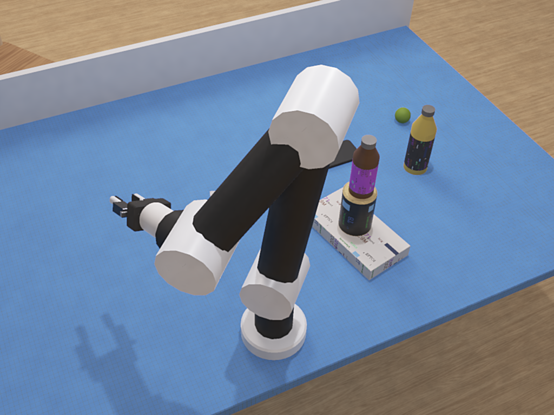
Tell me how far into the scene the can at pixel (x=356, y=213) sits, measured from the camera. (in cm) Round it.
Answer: 144
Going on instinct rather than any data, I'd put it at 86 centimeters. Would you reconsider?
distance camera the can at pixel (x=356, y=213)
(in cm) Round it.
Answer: 144
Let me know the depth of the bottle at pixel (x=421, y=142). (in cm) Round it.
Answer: 161
